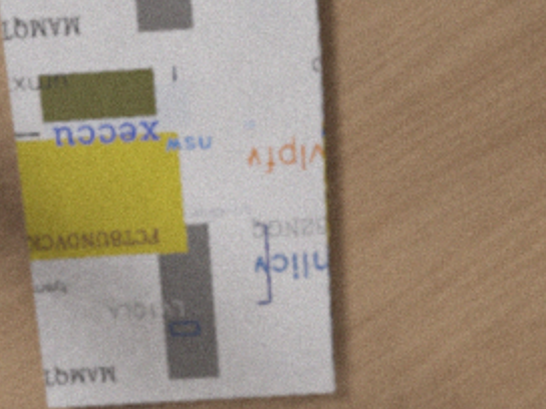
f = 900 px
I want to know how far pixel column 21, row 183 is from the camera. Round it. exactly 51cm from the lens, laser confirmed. 51cm
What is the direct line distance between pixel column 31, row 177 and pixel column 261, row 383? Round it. around 18cm
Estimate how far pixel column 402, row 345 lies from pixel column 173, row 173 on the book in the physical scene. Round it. around 17cm
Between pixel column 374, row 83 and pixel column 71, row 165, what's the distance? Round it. around 18cm
